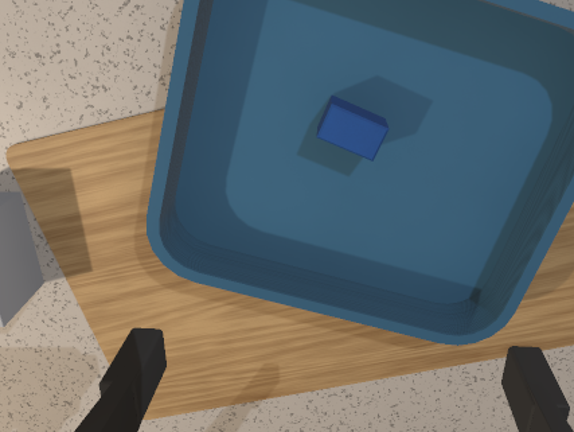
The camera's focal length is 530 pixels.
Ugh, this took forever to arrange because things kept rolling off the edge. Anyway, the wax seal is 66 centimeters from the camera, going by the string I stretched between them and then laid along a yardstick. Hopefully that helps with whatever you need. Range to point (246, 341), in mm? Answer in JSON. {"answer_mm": 357}
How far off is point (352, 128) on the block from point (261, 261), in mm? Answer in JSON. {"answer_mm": 104}
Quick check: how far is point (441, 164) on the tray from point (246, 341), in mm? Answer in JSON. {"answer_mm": 172}
